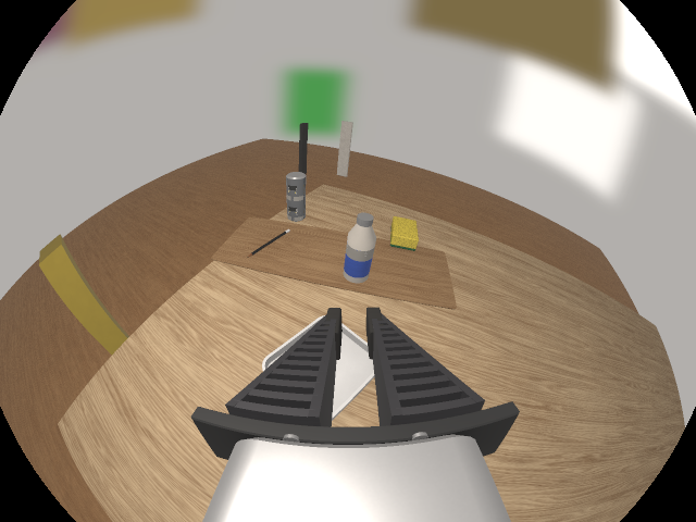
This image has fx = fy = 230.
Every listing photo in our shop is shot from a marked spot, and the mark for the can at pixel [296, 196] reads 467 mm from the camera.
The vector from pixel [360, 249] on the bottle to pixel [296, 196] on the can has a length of 216 mm.
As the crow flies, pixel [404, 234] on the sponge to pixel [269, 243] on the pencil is 265 mm.
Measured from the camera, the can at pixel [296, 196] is 467 mm away.
